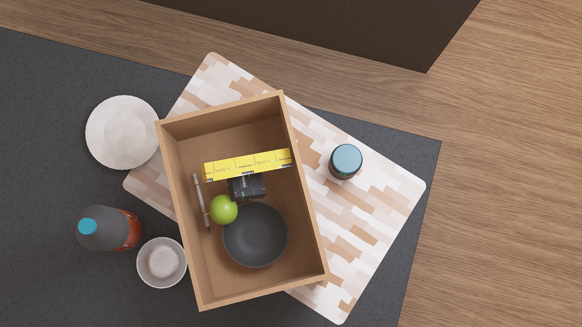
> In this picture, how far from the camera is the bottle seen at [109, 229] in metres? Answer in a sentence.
Its depth is about 1.37 metres.
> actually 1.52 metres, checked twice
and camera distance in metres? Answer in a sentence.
You said it's 1.52 metres.
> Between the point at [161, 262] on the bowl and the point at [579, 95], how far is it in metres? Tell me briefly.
Straight line: 1.68 metres.
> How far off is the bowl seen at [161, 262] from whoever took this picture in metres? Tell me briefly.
1.79 metres from the camera.
